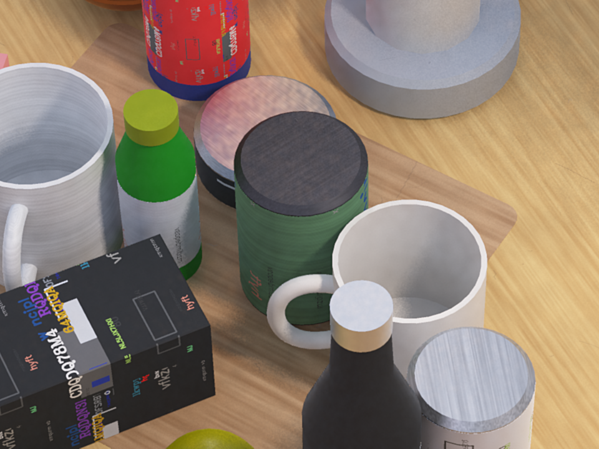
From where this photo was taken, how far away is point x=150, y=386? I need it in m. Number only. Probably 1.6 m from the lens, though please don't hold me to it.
1.56
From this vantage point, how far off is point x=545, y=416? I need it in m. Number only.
1.59
